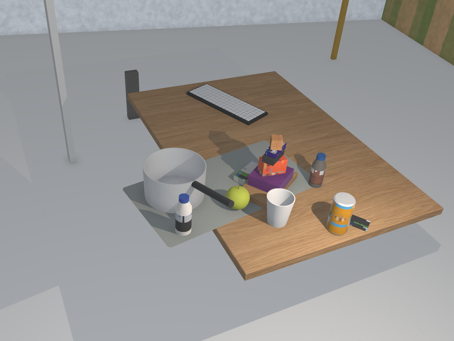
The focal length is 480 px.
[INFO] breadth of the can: 0.06m.
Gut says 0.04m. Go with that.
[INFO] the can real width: 0.06m.
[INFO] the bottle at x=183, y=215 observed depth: 1.38m.
